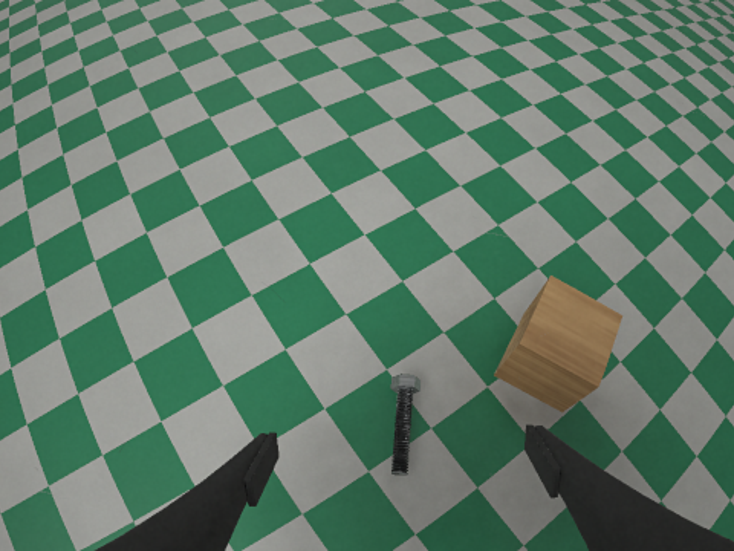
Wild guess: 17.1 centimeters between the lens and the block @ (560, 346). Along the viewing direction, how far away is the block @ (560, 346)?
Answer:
Measured from the camera, the block @ (560, 346) is 15.6 centimeters away.
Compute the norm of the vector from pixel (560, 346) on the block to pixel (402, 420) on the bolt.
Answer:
A string stretched from pixel (560, 346) on the block to pixel (402, 420) on the bolt would measure 6 centimeters.
